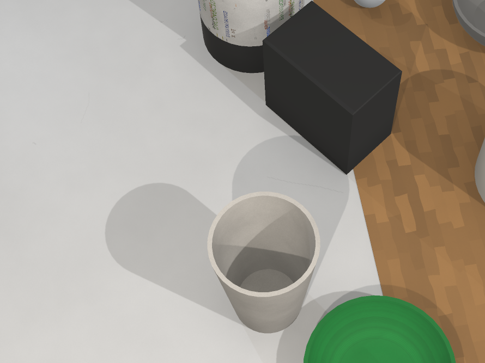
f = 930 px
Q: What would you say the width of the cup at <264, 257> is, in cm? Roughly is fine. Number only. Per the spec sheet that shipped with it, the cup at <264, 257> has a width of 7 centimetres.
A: 7
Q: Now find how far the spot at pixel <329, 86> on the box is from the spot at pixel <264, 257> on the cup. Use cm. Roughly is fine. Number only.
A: 13
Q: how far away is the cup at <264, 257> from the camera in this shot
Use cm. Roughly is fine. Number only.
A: 68
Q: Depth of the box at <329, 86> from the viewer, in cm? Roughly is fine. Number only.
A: 67
